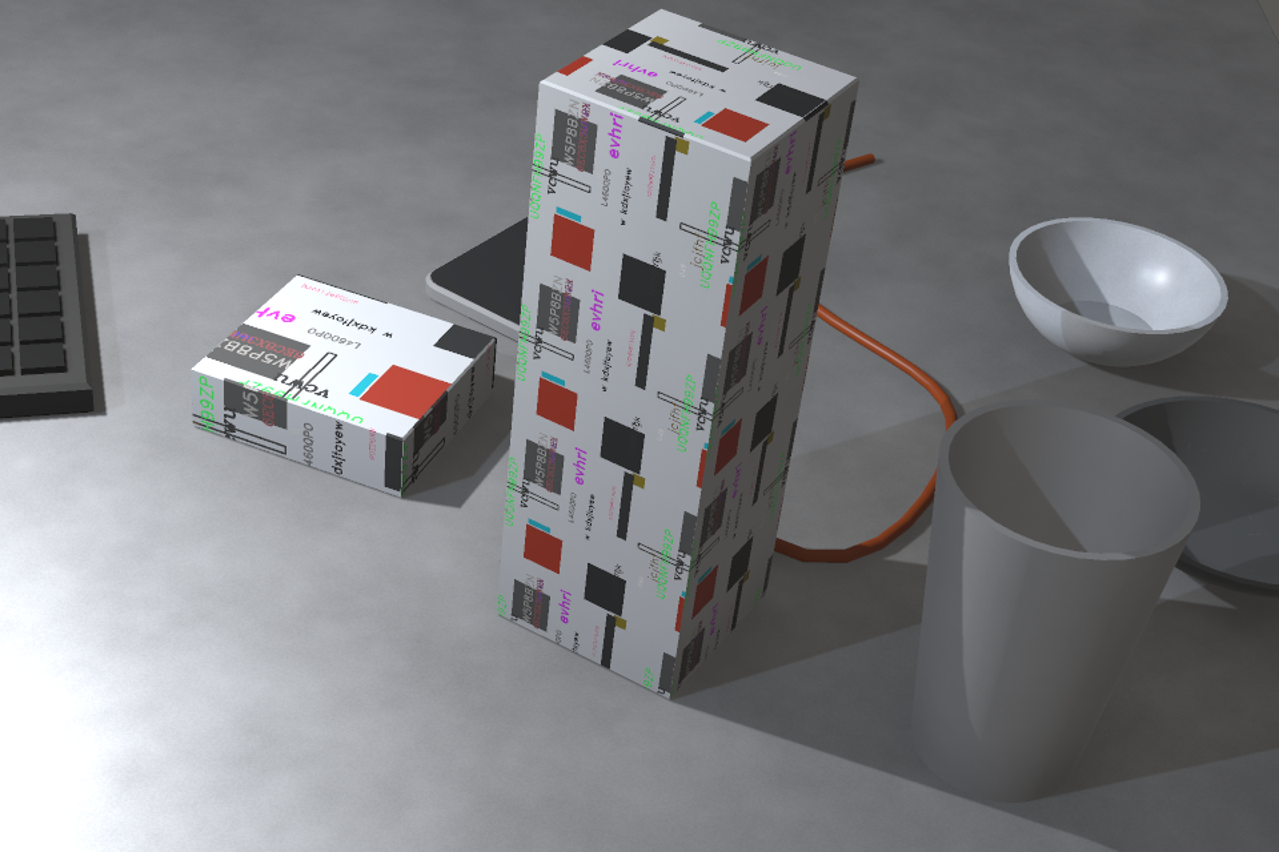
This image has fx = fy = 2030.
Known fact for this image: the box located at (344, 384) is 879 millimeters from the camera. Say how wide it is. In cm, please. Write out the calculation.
Depth = 87.9 cm (given)
Edges: (222, 342), (465, 423)
Size in pixels = √((465 − 222)² + (423 − 342)²) = 256 px
Real size = depth × size in pixels ÷ focal length = 87.9 × 256 ÷ 2030 = 11.1 cm
